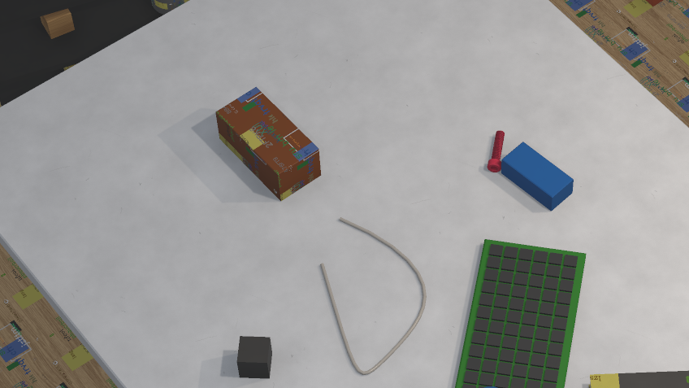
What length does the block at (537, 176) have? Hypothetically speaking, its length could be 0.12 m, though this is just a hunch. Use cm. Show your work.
Distance from the camera ≈ 254.5 cm
Edge pixels: (508, 154), (565, 197)
Span in the image = √((565 - 508)² + (197 - 154)²) = 71 px
Focal length ≈ 1970 px
Physical span = distance from the camera · span in the image / focal length = 254.5 · 71 / 1970 = 9.2 cm
